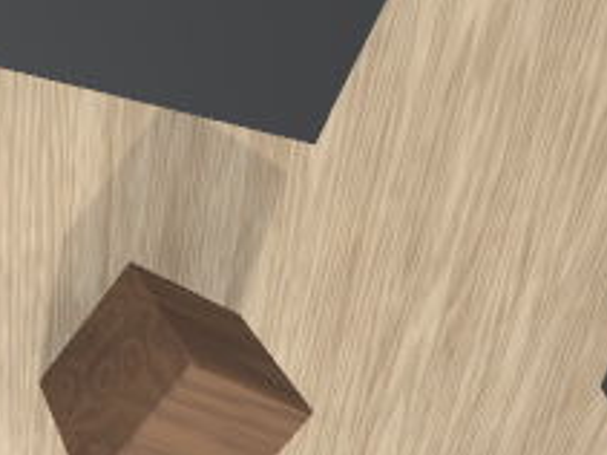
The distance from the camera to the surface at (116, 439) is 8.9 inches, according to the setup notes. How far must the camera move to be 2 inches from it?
6.9 inches
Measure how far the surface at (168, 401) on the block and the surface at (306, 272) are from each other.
3.2 inches
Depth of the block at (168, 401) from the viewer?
8.7 inches
